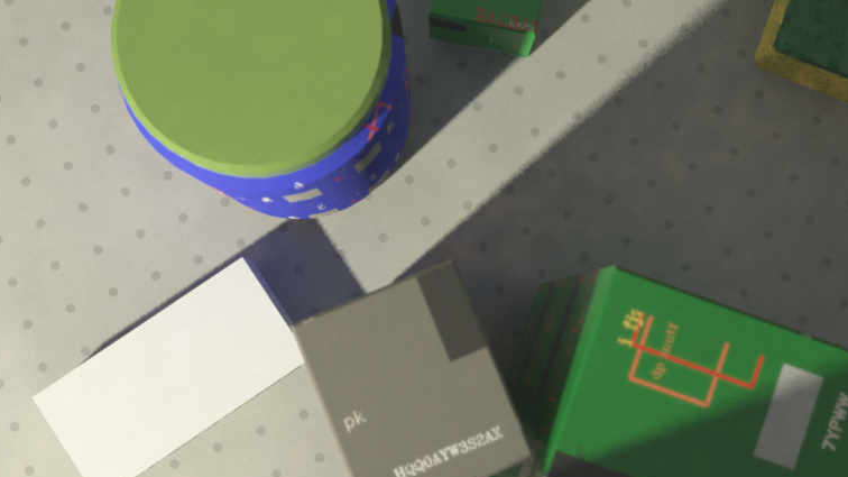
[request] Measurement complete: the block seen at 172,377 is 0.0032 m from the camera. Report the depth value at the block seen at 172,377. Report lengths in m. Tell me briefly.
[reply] That 0.0032 m doesn't fit this picture. I'd estimate 0.456 m.
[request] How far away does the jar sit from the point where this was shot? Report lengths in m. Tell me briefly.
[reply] The jar sits about 0.351 m away.
